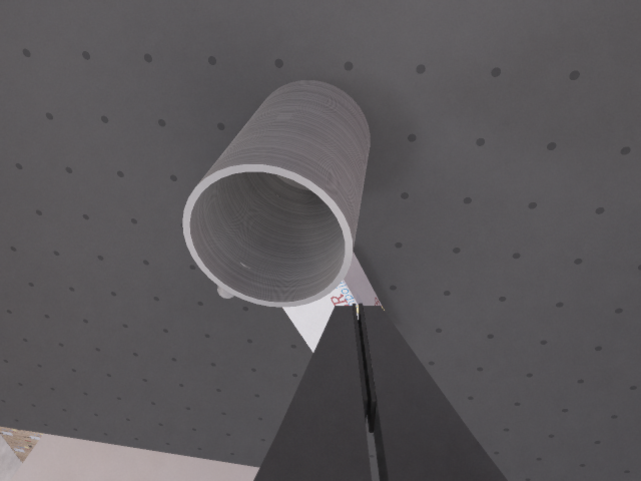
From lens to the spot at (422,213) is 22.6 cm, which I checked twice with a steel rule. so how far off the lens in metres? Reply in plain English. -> Depth: 0.226 m.
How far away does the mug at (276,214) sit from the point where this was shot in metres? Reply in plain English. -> The depth is 0.201 m.
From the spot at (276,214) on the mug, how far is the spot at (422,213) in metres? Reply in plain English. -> I get 0.076 m.
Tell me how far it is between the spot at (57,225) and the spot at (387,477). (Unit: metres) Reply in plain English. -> 0.272 m
